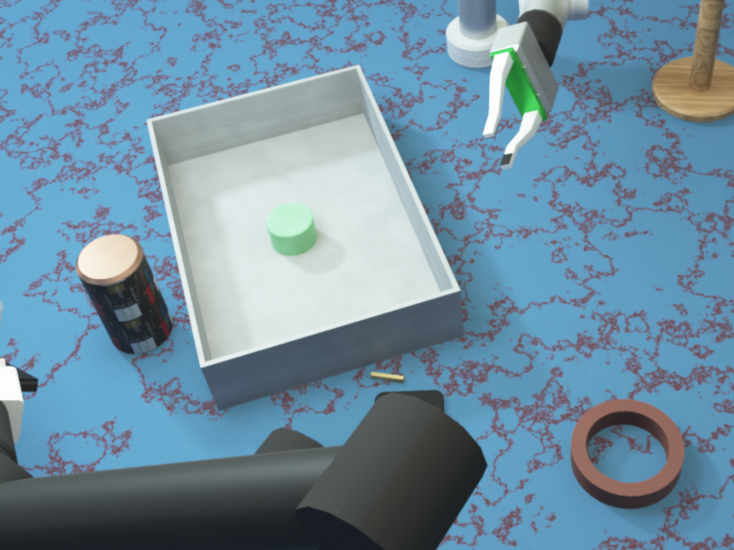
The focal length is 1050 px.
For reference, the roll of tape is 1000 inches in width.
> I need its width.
I think there's been a mix-up: it looks like 4 inches, not 1000 inches.
